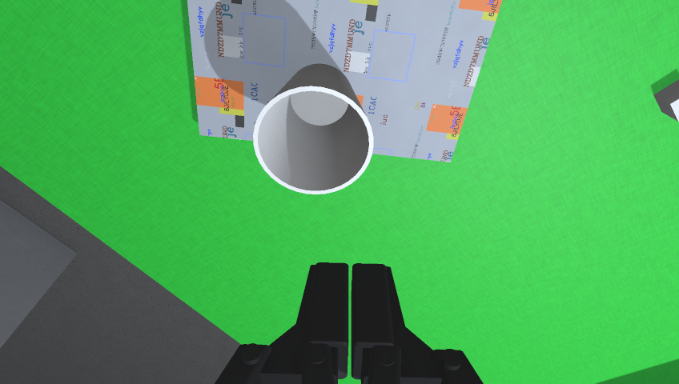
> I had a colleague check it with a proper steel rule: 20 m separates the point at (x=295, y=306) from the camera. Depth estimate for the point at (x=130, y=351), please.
Approx. 64.4 in
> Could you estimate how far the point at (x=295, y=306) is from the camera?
Roughly 19.9 in. The 20 m figure must have the wrong number or unit.
